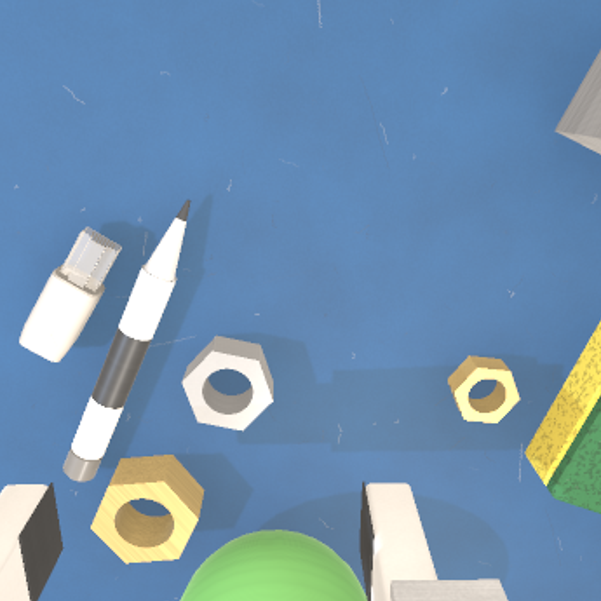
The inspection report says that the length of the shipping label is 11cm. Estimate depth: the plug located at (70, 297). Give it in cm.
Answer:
19.1
